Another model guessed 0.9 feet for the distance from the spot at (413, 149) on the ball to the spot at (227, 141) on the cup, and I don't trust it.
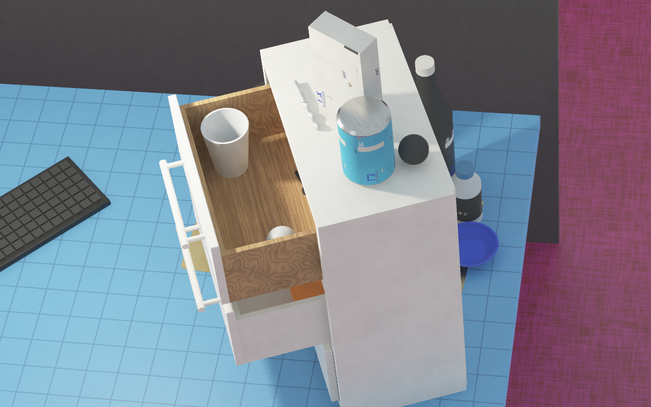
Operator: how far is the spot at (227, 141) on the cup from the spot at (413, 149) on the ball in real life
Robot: 1.2 feet.
